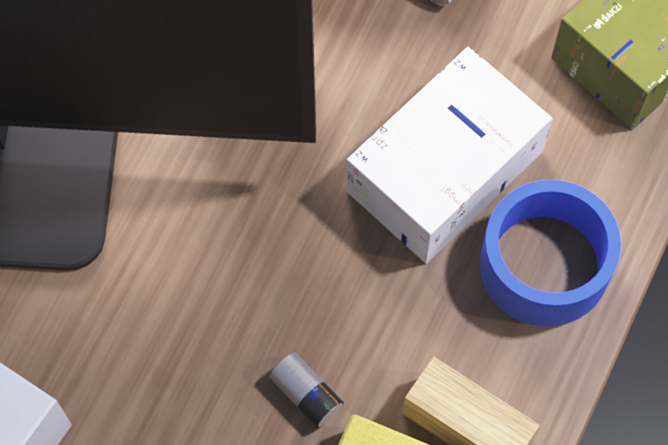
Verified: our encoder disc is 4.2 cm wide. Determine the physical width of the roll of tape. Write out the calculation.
Distance ≈ 111.8 cm
Edge pixels: (485, 237), (615, 269)
Apparent size = √((615 − 485)² + (269 − 237)²) = 134 px
Focal length ≈ 1610 px
Real size = distance × apparent size ÷ focal length = 111.8 × 134 ÷ 1610 = 9.3 cm
